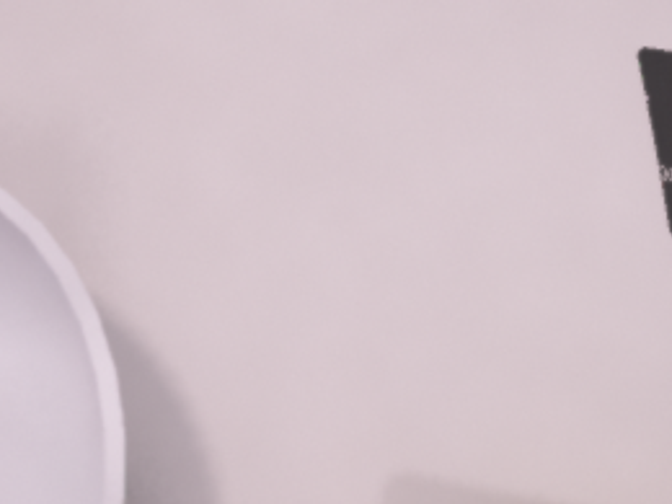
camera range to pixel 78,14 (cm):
17.8
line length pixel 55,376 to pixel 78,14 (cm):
9
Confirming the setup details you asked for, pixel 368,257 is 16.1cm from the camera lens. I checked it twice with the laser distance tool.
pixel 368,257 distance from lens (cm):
16.1
